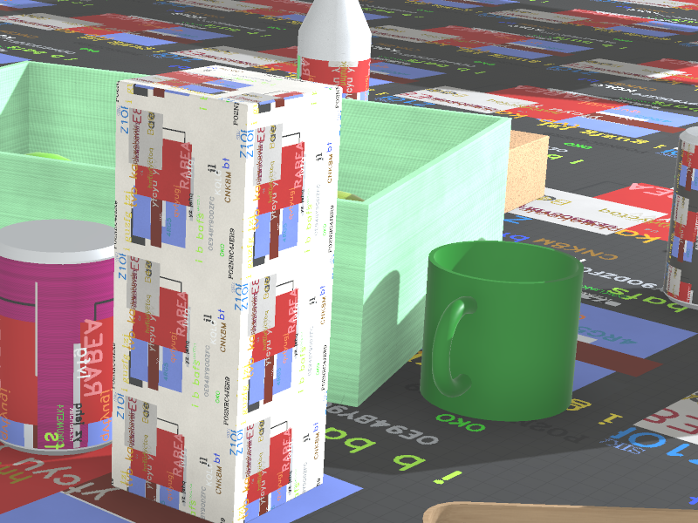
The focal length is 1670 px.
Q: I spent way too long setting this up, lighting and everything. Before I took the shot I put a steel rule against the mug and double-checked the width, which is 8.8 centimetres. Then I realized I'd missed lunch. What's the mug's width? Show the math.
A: Physical size = 8.8 cm (from the question)
Answer: 8.8 cm
